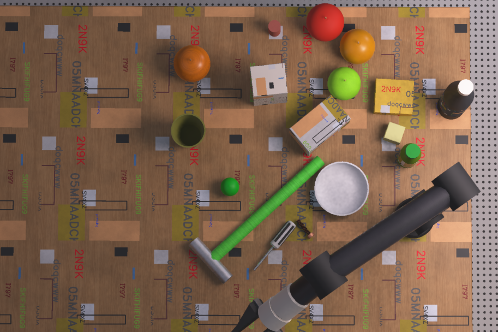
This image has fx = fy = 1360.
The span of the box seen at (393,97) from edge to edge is 8 centimetres.
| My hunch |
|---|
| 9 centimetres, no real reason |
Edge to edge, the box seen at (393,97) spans 8 centimetres.
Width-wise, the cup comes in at 7 centimetres.
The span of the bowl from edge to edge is 11 centimetres.
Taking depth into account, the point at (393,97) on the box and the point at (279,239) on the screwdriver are 39 centimetres apart.
